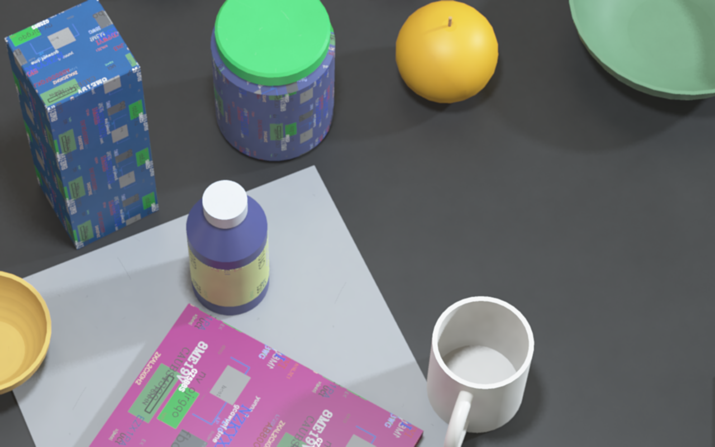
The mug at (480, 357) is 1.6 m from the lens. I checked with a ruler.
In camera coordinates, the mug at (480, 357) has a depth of 1.6 m.
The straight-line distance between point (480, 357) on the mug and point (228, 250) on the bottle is 0.2 m.
